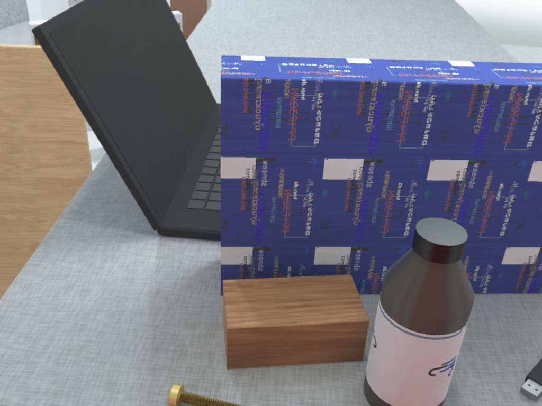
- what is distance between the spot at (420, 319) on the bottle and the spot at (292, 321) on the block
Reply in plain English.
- The distance is about 4 inches.
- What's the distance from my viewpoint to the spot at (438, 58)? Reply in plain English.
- The spot at (438, 58) sits about 44.7 inches away.
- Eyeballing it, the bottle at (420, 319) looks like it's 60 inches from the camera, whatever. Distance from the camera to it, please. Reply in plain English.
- I'd say 13.3 inches.
